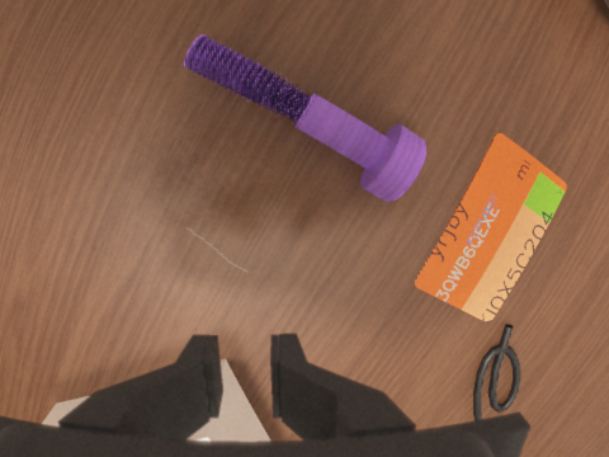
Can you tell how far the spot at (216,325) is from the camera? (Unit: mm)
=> Roughly 195 mm.
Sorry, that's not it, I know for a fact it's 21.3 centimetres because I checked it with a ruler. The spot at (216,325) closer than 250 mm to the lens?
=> Yep.
